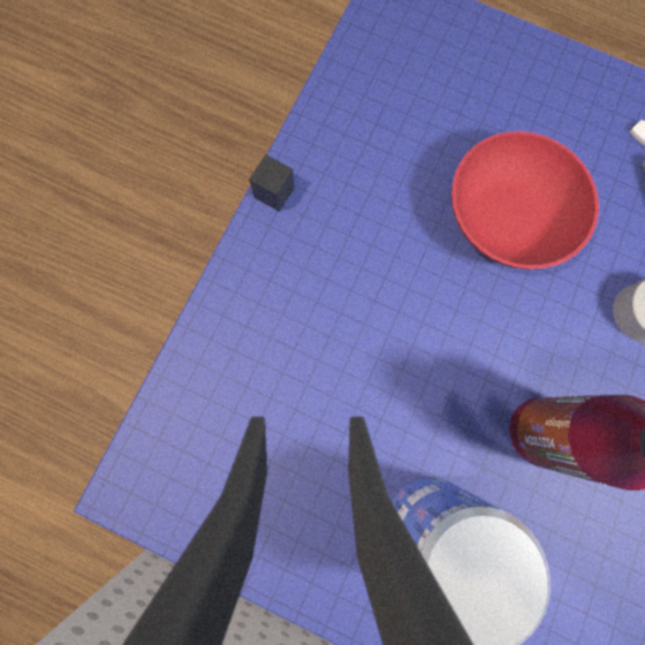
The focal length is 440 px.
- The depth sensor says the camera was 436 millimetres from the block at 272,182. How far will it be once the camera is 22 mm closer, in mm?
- 414 mm
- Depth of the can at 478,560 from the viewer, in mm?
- 288 mm
